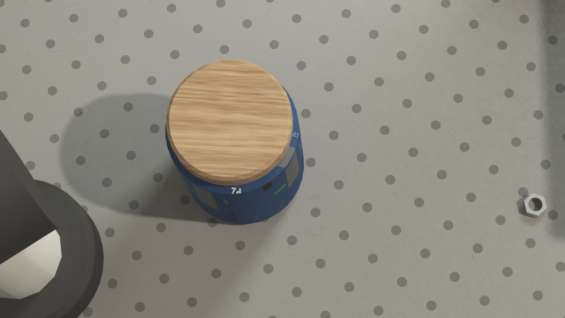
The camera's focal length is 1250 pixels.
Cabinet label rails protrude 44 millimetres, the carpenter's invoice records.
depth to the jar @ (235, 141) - 698 millimetres
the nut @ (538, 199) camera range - 787 millimetres
